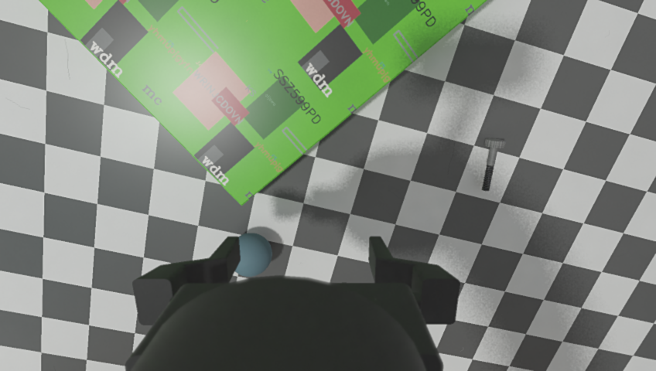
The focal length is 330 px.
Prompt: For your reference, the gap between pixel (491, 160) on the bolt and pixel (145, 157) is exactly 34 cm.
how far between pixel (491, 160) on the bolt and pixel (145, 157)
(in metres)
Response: 0.34 meters

